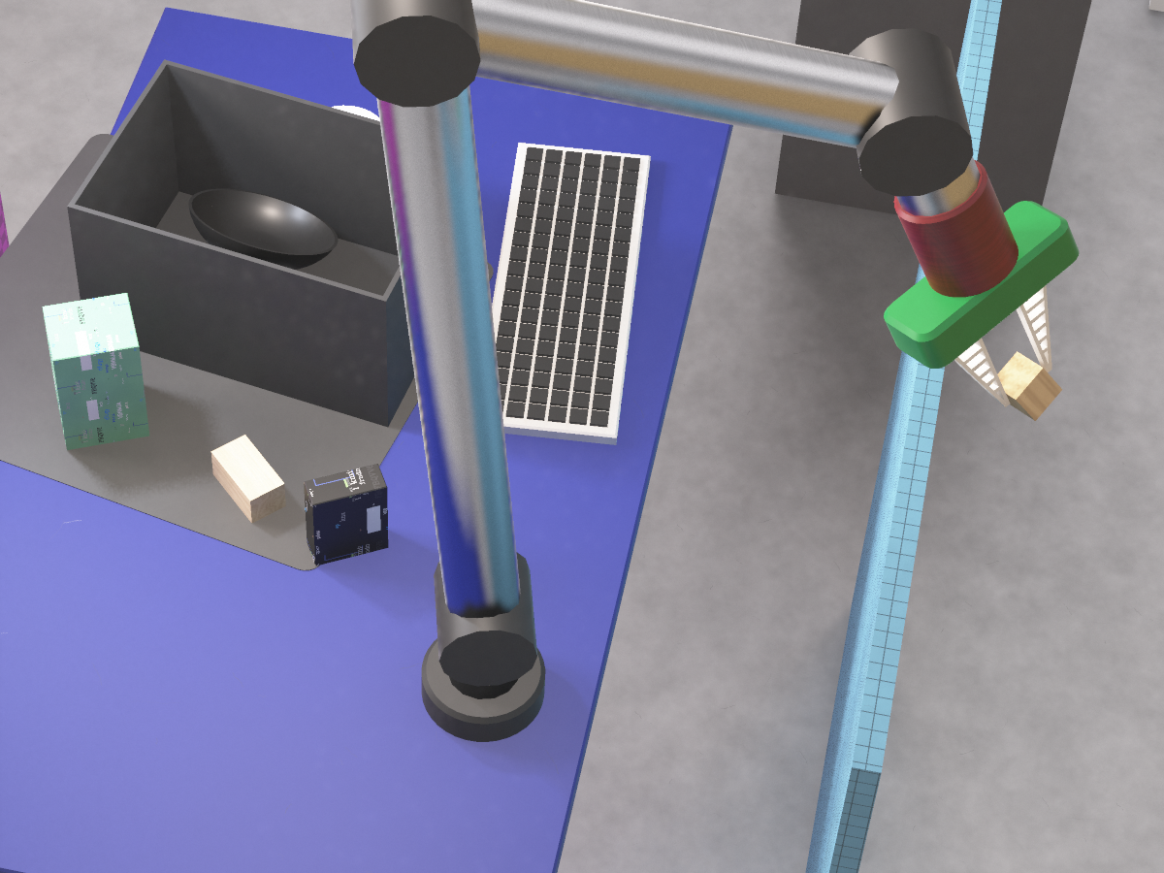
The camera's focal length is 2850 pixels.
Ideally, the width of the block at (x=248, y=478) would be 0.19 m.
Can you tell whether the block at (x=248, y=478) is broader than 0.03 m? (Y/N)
Y
